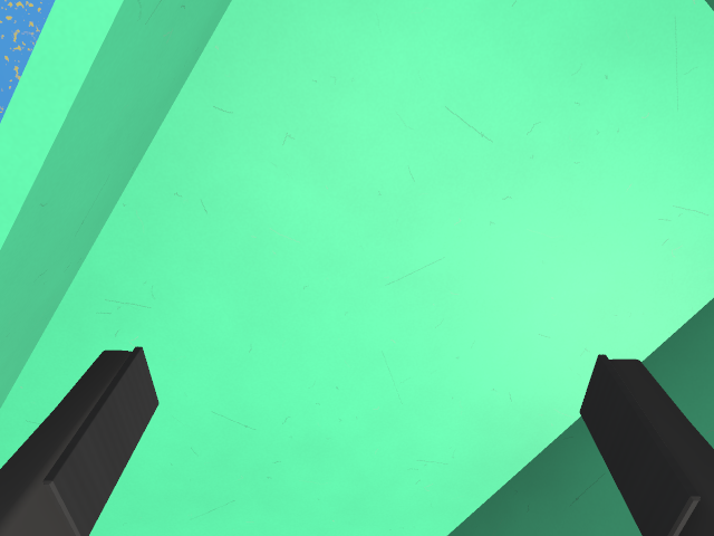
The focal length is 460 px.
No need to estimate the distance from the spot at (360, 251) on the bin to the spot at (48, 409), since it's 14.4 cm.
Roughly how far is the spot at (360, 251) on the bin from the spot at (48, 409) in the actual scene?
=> 14.4 cm
